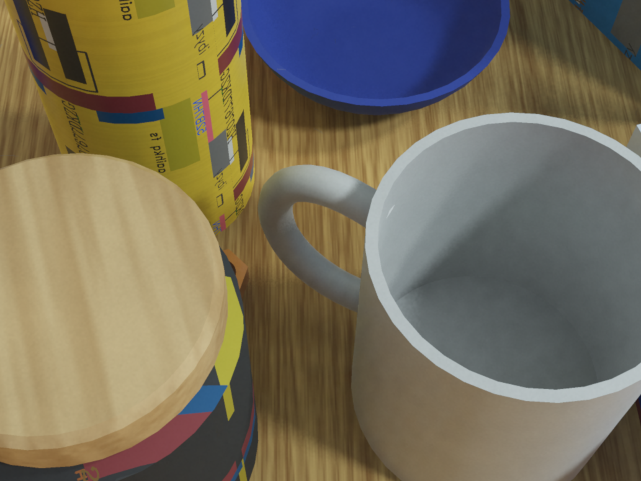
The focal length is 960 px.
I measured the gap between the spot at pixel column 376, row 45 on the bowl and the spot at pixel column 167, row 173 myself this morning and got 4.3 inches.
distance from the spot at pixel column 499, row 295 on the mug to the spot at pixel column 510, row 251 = 0.7 inches
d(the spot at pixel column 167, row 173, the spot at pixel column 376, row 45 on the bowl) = 4.3 inches
